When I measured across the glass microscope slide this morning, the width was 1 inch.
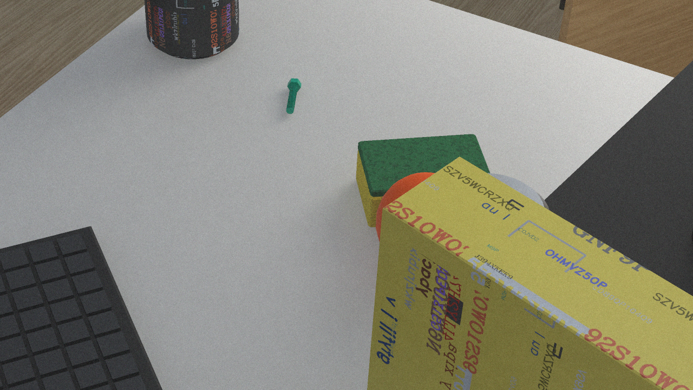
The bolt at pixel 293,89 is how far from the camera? 38 inches, roughly.
